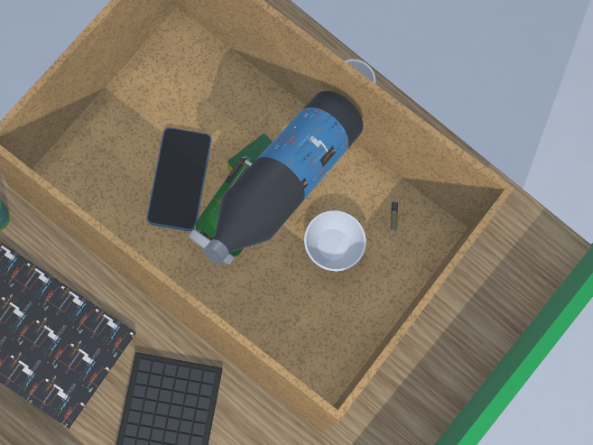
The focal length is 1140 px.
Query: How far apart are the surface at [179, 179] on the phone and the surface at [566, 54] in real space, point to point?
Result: approx. 5 feet
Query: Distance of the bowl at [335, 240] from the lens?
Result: approx. 6 feet
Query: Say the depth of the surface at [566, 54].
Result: approx. 9 feet
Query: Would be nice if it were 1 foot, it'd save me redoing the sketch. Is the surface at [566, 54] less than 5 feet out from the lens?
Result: nope
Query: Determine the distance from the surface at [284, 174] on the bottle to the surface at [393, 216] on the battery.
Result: approx. 1 foot
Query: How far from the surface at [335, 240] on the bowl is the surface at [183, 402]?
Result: approx. 1 foot
